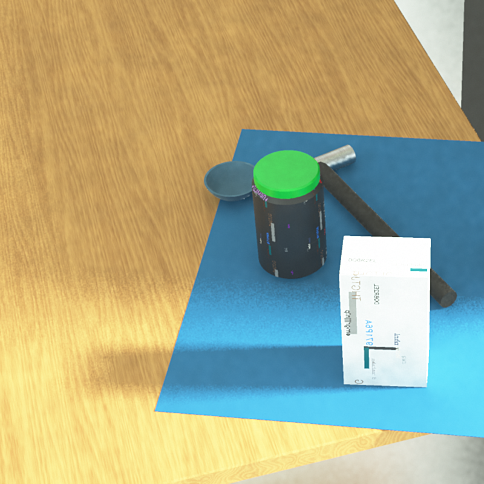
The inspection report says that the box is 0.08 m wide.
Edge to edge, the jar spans 0.07 m.
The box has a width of 0.08 m.
